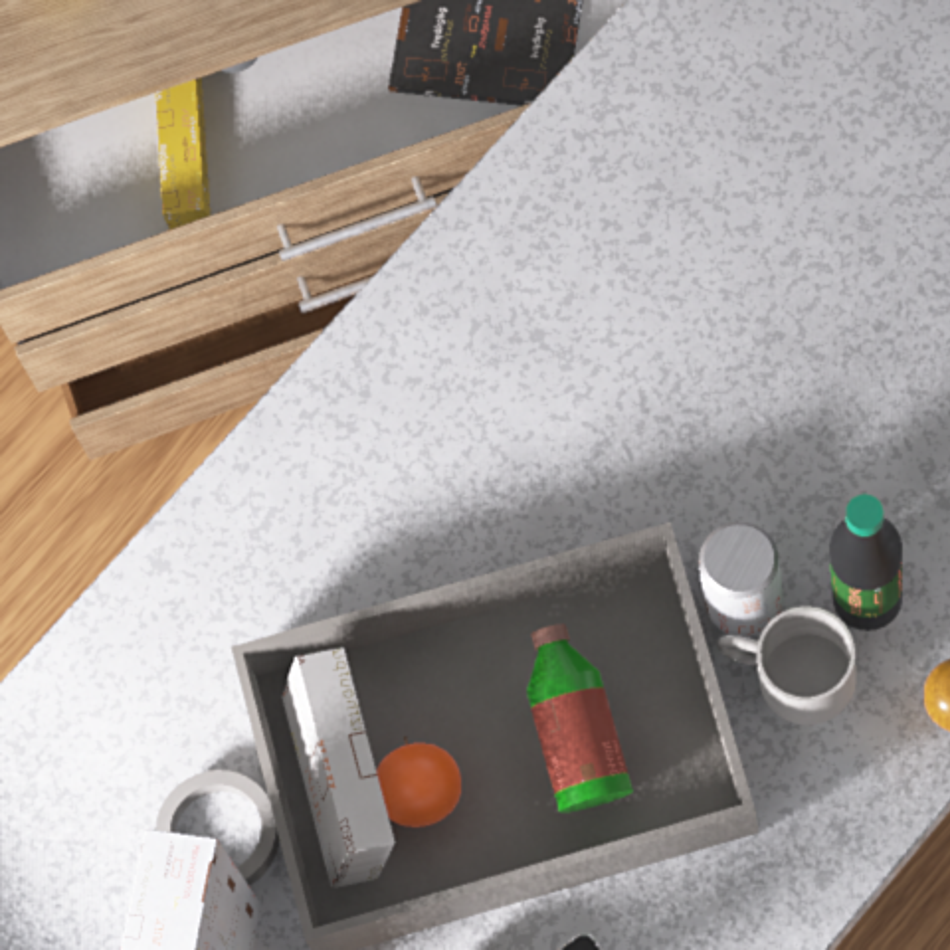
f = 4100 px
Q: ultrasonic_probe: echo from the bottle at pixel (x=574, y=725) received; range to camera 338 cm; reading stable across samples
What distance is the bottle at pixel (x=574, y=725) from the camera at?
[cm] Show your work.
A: Distance ≈ 338.0 cm (your figure)
Answer: 338.0 cm
